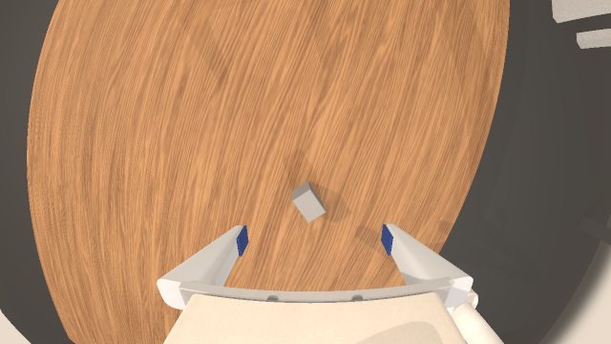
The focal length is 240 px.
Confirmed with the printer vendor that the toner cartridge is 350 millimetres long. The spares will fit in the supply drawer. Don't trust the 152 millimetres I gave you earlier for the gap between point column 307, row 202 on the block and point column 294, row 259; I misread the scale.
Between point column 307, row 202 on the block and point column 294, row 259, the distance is 99 millimetres.
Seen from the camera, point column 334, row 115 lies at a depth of 258 millimetres.
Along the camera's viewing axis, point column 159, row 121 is 246 millimetres out.
